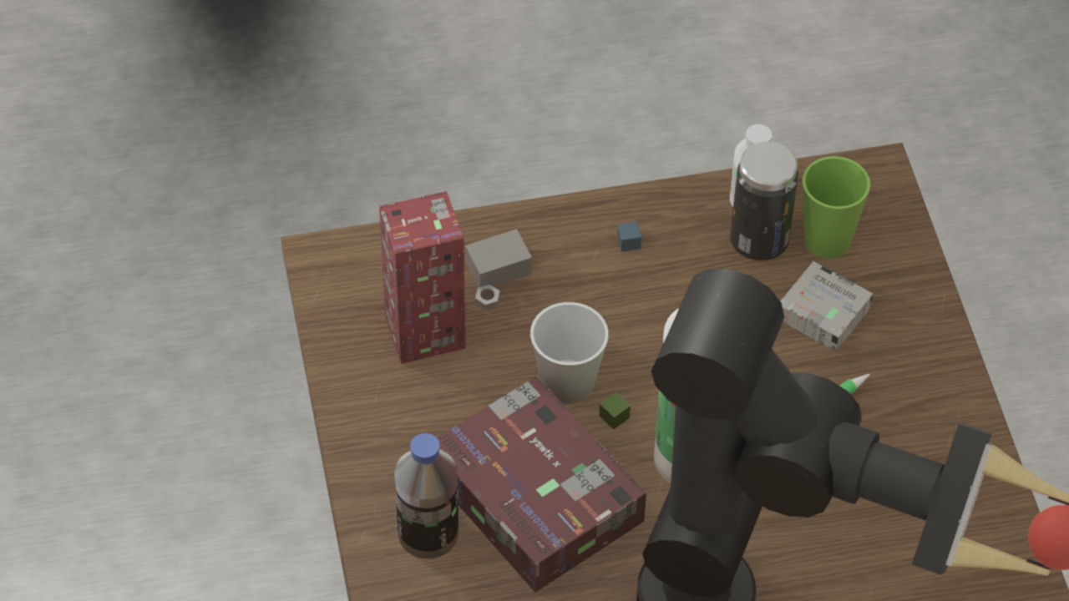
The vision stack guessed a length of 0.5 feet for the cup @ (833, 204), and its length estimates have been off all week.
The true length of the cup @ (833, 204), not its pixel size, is 0.4 feet.
